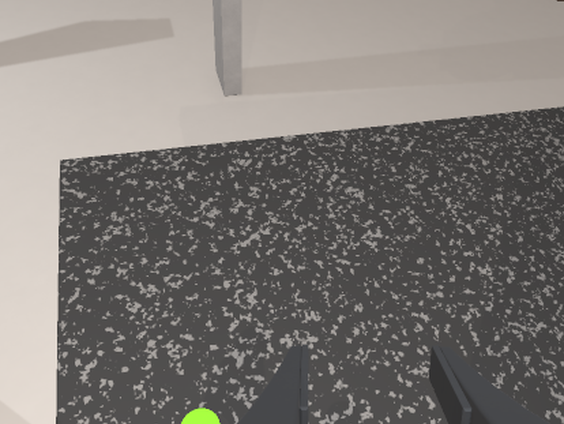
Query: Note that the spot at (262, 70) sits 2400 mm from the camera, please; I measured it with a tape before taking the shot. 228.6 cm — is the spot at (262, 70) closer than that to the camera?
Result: no
